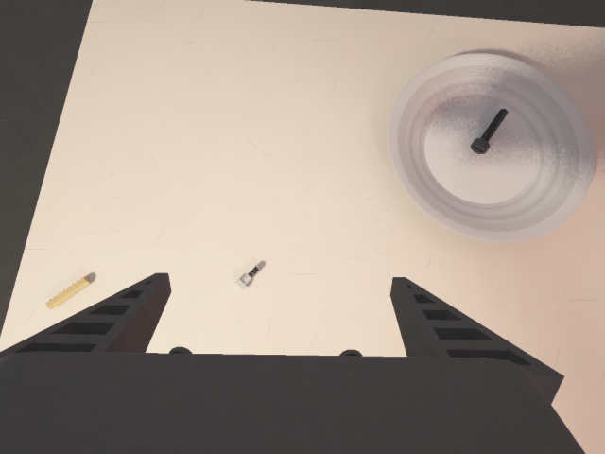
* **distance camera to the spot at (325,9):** 386 millimeters
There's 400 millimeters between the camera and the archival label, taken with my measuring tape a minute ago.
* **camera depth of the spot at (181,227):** 331 millimeters
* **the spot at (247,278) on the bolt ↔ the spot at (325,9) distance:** 297 millimeters
